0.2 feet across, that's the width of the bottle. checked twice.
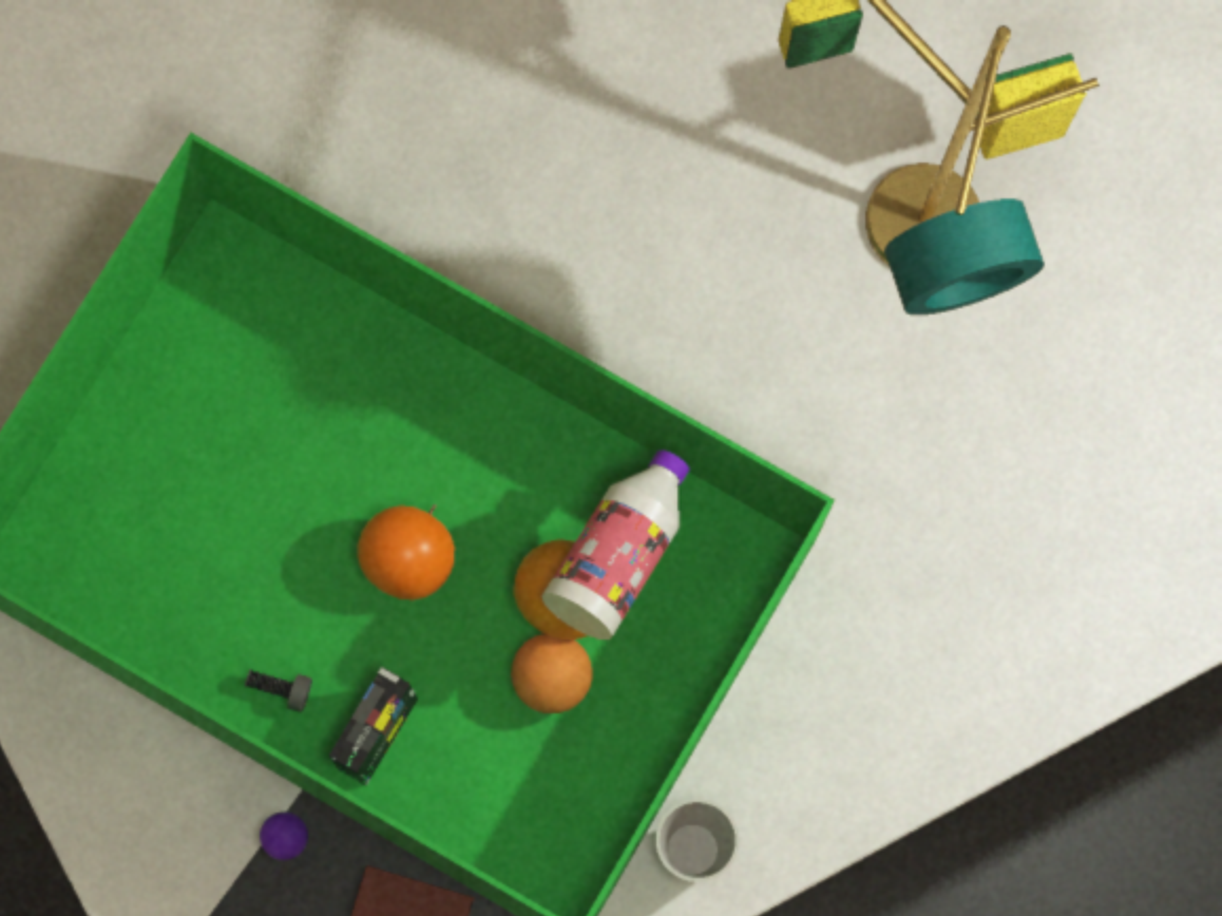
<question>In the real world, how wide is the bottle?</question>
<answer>Based on your figure, 0.2 feet.</answer>
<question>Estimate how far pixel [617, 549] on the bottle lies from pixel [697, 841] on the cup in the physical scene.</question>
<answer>0.9 feet</answer>
